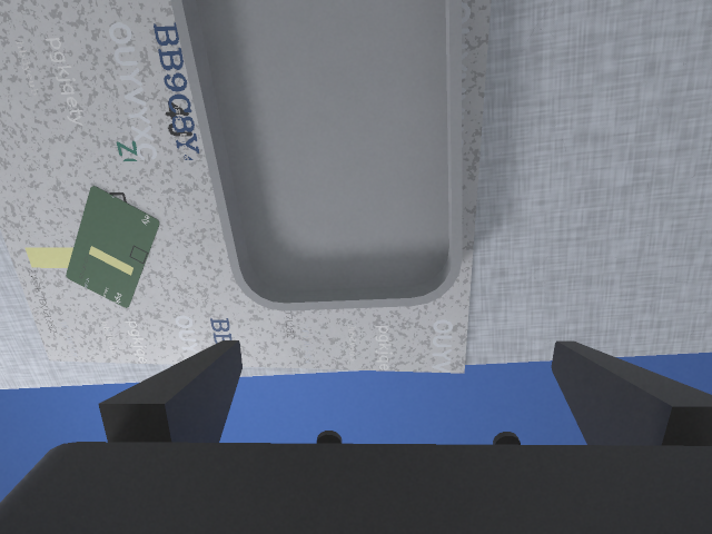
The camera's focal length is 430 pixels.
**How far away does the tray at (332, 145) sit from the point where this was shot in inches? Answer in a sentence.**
The distance from the camera to the tray at (332, 145) is 10.9 inches.

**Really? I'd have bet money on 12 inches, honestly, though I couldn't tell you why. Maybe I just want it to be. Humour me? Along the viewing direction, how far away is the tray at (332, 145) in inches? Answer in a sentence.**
Measured from the camera, the tray at (332, 145) is 10.9 inches away.

